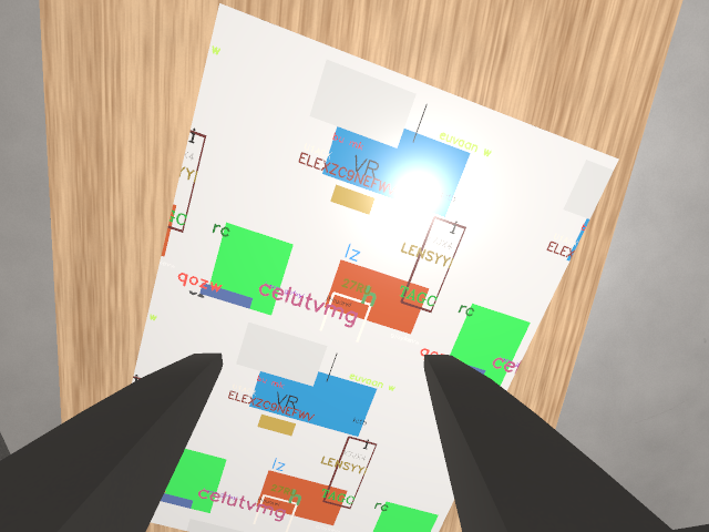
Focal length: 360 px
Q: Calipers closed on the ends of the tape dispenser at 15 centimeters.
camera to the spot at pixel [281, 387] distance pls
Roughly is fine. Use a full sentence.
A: In camera coordinates, the spot at pixel [281, 387] has a depth of 21 centimeters.
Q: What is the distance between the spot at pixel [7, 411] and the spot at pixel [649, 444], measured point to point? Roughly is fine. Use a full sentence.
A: Between the spot at pixel [7, 411] and the spot at pixel [649, 444], the distance is 39 centimeters.
